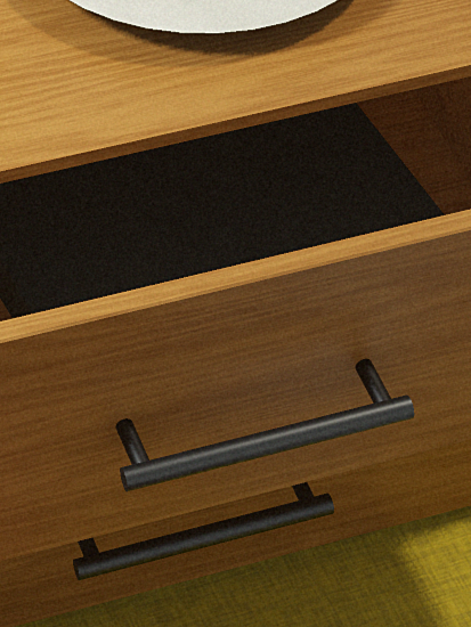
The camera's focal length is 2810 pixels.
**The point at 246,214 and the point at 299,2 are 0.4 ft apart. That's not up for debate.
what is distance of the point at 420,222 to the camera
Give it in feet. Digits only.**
3.6

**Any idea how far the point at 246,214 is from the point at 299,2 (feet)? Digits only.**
0.4

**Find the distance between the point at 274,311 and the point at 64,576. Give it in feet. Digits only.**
0.8

